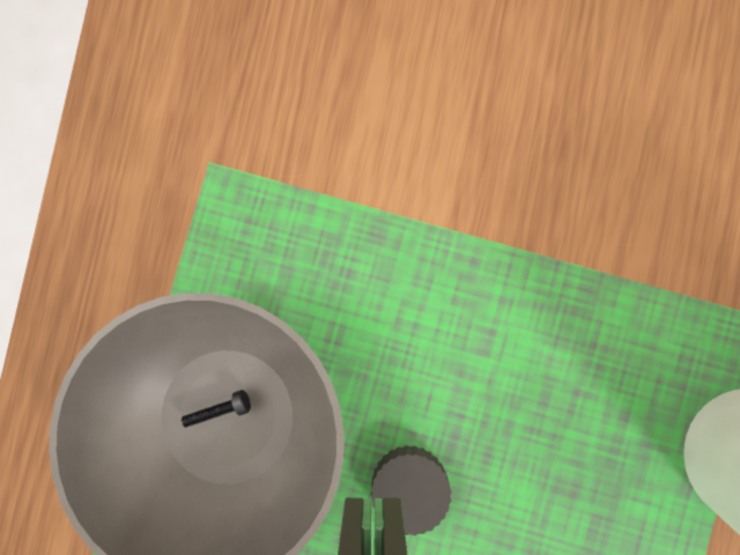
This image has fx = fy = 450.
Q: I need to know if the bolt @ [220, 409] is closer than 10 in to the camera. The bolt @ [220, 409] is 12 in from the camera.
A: nope
